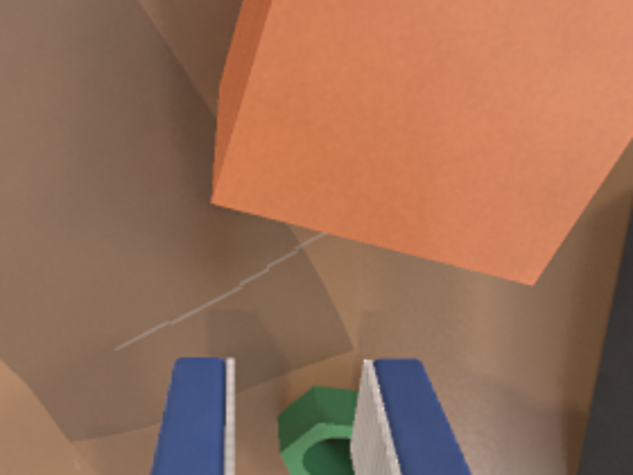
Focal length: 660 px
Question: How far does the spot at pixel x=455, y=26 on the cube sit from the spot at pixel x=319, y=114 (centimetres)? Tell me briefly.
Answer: Looks like 1.4cm.

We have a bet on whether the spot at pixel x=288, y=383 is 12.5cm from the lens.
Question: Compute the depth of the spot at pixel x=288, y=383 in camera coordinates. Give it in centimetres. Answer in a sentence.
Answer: It's about 12.9cm away.

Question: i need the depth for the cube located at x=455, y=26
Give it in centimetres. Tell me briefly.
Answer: Maybe 6cm.

